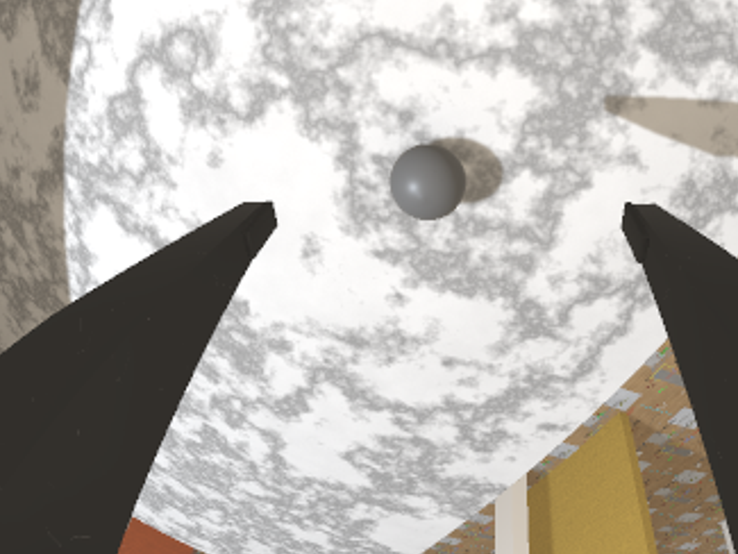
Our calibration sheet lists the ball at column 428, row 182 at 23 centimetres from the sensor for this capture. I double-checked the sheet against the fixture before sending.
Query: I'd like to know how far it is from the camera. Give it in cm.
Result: 23 centimetres.
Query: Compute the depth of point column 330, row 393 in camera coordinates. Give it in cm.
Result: 40.9 centimetres.
